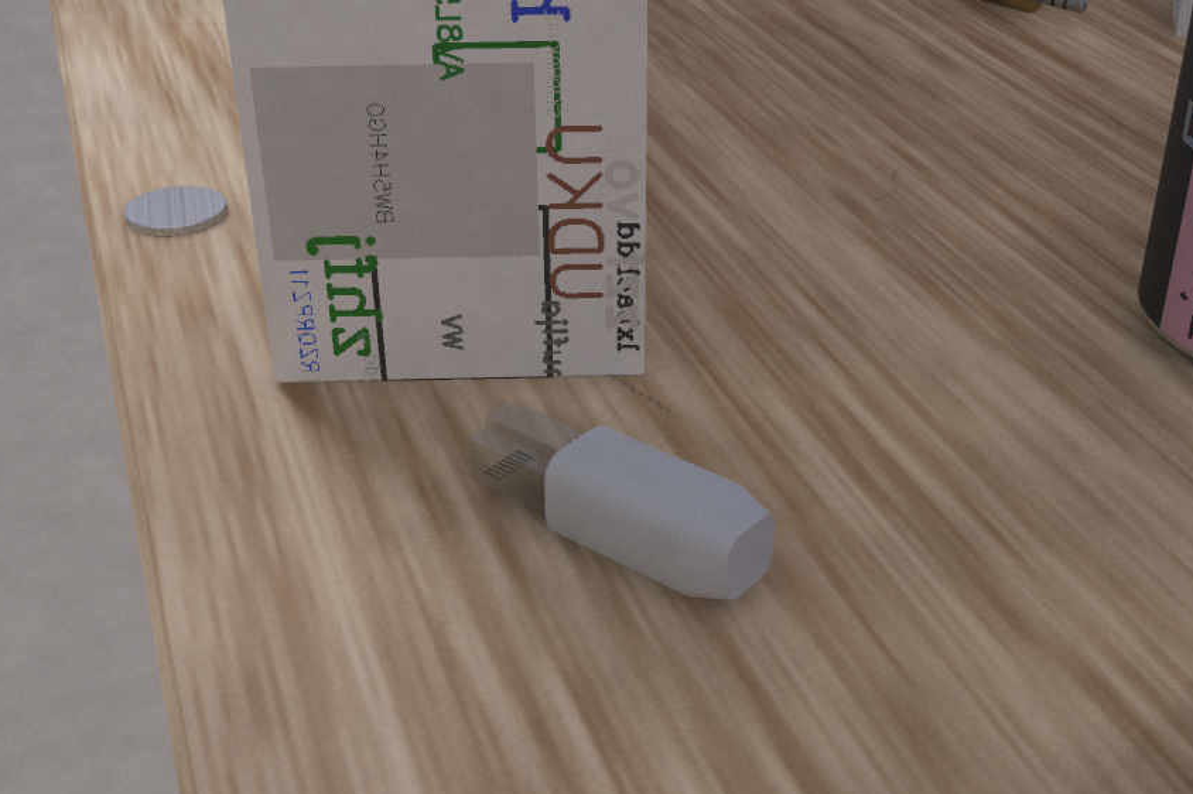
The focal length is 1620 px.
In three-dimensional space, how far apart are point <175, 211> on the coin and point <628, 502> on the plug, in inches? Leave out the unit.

5.6

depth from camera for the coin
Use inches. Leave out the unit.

12.4

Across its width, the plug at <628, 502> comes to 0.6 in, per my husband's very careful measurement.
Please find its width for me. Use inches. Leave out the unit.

0.6

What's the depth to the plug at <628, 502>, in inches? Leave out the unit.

8

